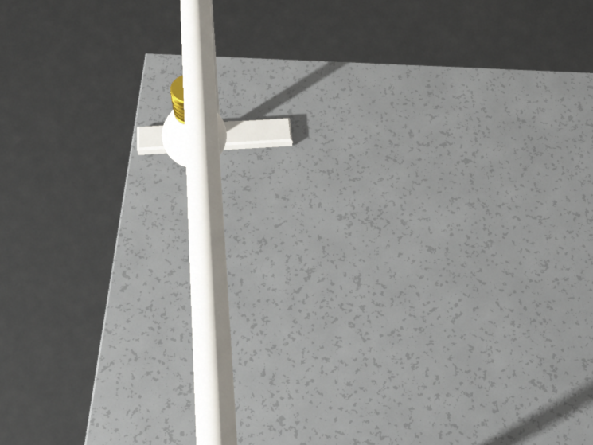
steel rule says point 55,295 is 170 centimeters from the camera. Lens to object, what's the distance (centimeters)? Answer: 170 centimeters
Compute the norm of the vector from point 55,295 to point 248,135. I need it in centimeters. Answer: 105.1 centimeters
